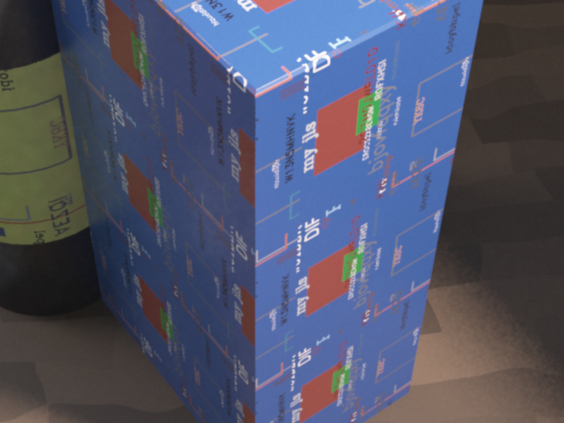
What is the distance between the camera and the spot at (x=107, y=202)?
approx. 34.3 cm
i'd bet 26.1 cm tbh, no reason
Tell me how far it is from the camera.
approx. 34.3 cm
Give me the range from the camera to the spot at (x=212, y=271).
approx. 29.5 cm
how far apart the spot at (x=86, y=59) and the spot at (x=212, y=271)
approx. 6.4 cm
